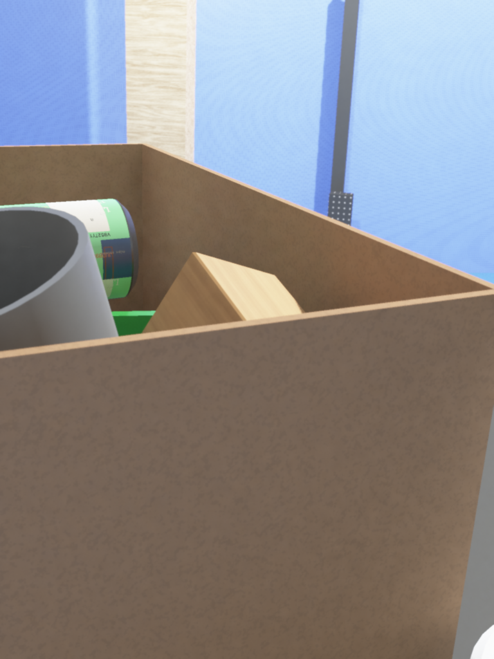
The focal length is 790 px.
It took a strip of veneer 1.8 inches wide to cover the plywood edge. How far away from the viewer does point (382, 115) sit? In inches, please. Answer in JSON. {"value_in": 122.5}
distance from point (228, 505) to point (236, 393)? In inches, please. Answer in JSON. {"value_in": 1.5}
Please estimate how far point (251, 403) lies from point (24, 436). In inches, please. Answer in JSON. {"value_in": 2.6}
